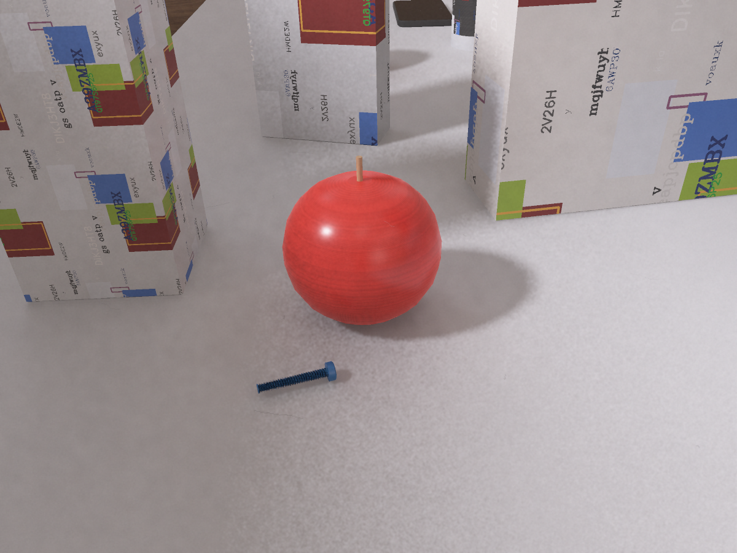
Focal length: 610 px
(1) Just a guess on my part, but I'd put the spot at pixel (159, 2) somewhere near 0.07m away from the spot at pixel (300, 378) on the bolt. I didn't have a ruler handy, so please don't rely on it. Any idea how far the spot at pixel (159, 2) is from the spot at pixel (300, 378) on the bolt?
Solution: 0.18m
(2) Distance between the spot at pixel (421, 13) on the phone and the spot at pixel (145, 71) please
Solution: 0.65m
